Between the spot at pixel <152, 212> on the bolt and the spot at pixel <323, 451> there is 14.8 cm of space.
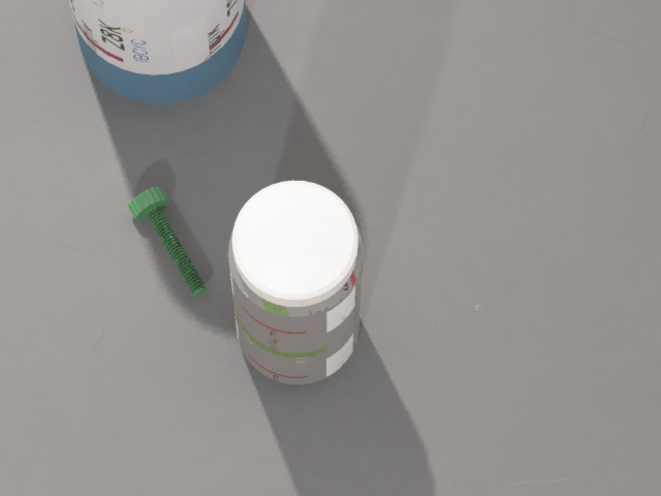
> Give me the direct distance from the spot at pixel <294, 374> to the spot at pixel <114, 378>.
9.3 cm
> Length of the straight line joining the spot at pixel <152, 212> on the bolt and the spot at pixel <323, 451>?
14.8 cm
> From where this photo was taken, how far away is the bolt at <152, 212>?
124.3 cm
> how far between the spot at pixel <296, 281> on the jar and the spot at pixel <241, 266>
2.6 cm
